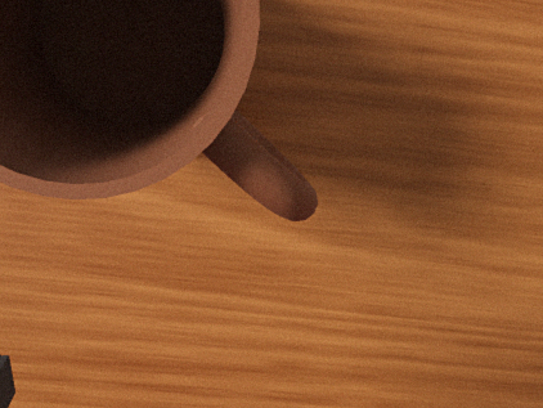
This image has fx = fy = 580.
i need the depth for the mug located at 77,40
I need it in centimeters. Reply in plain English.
I'd estimate 19cm.
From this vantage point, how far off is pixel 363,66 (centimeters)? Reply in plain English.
Around 21cm.
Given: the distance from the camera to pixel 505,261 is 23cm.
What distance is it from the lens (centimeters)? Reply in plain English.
From what you told me, 23cm.
